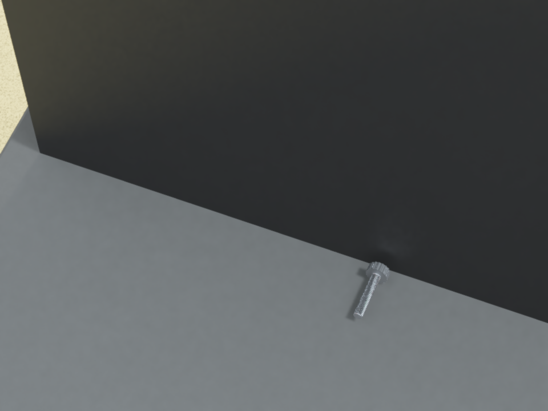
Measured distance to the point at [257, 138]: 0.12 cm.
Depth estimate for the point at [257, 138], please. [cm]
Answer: 0.12 cm can't be right. It looks like about 29.9 cm.
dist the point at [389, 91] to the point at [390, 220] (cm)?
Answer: 5.3 cm
